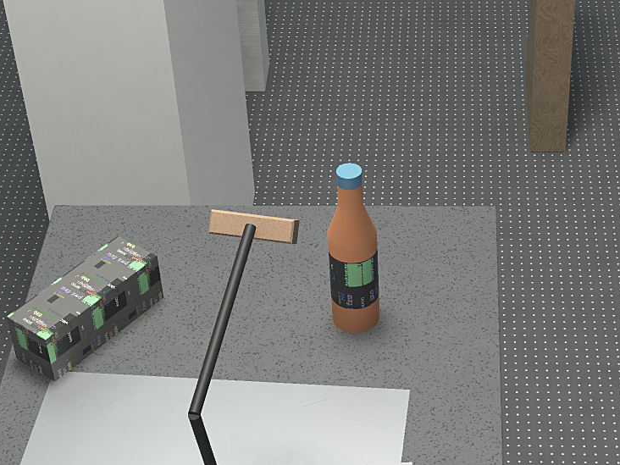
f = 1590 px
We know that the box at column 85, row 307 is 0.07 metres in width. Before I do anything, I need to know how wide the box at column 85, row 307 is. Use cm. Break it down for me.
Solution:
True size = 7.0 cm (from the question)
So the width is 7.0 cm.
